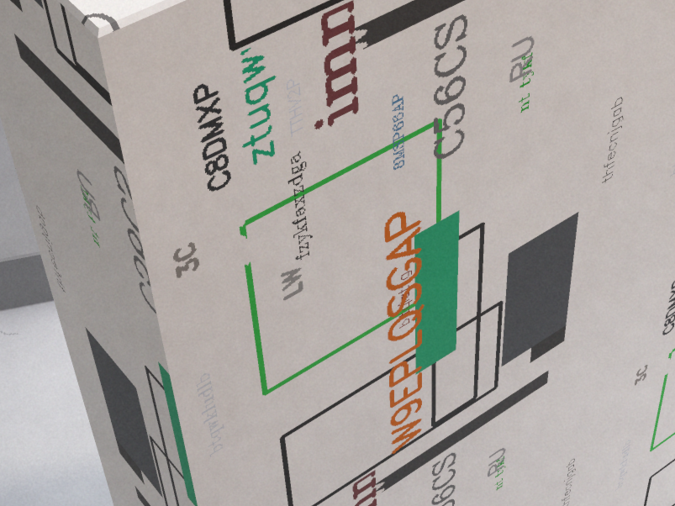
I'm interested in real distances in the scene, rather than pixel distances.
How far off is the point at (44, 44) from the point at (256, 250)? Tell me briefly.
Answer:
Straight-line distance, the point at (256, 250) to the point at (44, 44): 4.9cm.
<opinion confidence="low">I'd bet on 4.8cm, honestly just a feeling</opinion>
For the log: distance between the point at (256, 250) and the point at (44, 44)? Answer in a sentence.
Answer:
In the real scene, the point at (256, 250) and the point at (44, 44) are separated by 4.9cm, point to point.
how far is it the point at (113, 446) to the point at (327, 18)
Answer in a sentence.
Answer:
The direct distance between the point at (113, 446) and the point at (327, 18) works out to 13cm.
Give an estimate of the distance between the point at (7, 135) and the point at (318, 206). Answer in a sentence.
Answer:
The straight-line distance between the point at (7, 135) and the point at (318, 206) is 6cm.
